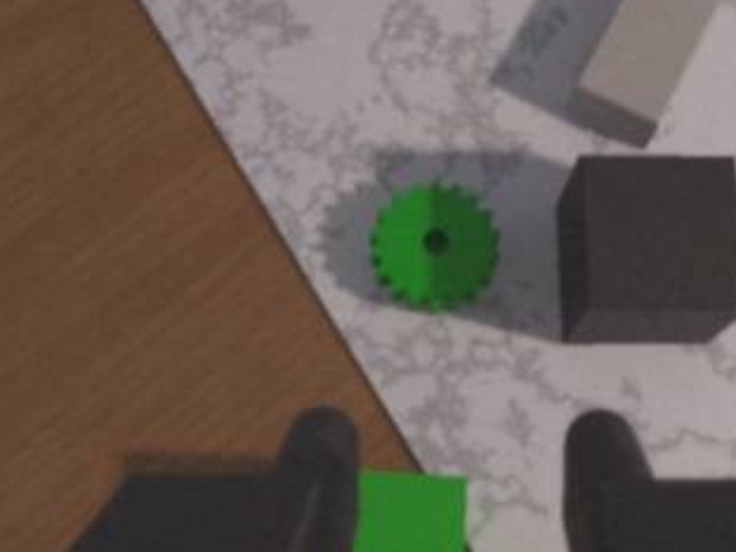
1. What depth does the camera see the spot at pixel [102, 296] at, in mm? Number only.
352
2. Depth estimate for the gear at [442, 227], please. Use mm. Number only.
341
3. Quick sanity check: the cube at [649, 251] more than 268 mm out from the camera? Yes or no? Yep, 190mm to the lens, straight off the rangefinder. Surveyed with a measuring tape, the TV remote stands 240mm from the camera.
no
